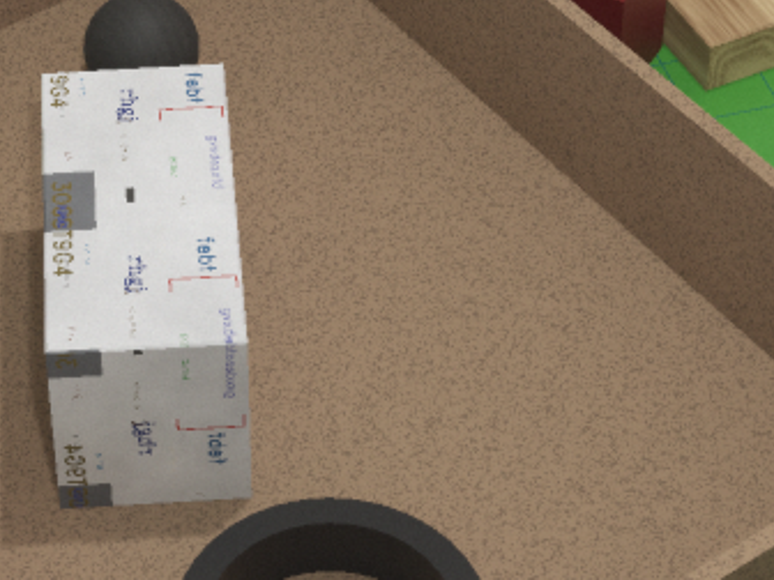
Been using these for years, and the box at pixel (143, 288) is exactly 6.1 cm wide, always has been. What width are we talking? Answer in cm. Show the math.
Actual span ≈ 6.1 cm (your figure)
So the width is 6.1 cm.
